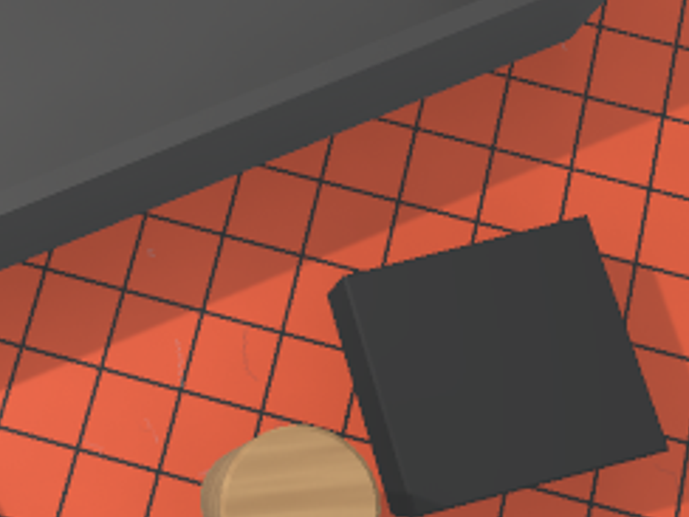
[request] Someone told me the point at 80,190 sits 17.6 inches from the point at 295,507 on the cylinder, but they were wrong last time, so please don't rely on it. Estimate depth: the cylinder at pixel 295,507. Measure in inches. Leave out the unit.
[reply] 6
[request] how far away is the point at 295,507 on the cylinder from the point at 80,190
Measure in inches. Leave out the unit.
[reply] 3.7
